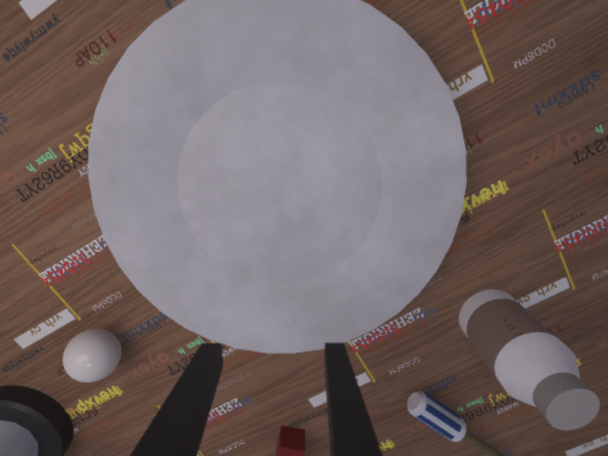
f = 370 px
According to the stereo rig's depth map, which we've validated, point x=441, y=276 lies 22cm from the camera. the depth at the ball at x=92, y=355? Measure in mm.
205
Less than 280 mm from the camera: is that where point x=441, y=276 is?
yes
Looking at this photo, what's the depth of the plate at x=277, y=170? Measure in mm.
196
